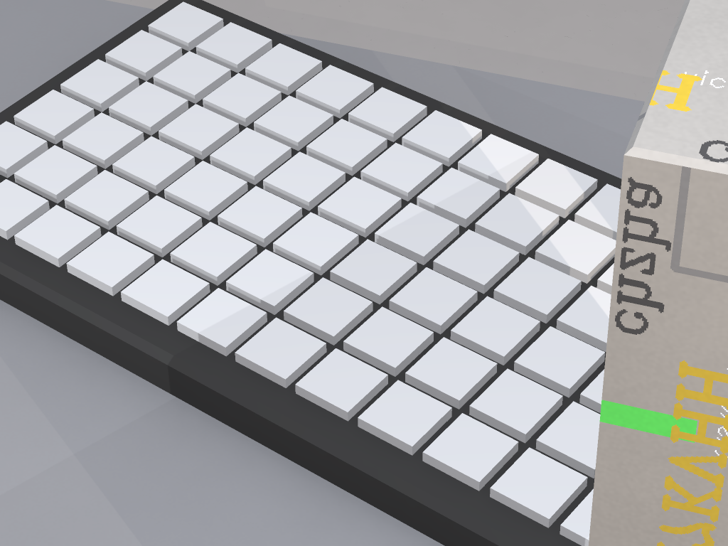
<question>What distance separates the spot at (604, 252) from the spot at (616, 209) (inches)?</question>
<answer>Approximately 0.7in</answer>
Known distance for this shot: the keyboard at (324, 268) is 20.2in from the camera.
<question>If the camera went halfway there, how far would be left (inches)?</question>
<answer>10.1in</answer>
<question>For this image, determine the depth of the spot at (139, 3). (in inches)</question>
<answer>Approximately 88.4in</answer>
